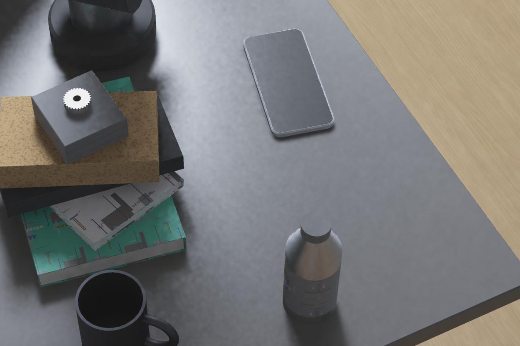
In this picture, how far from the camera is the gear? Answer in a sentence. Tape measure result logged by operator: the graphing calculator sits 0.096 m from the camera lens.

The distance between the lens and the gear is 1.46 m.

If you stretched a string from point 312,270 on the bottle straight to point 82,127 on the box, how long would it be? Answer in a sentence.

Taking depth into account, point 312,270 on the bottle and point 82,127 on the box are 0.29 m apart.

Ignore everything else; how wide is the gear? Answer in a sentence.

The width of the gear is 0.03 m.

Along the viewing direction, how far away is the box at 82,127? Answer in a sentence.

Seen from the camera, the box at 82,127 lies at a depth of 1.45 m.

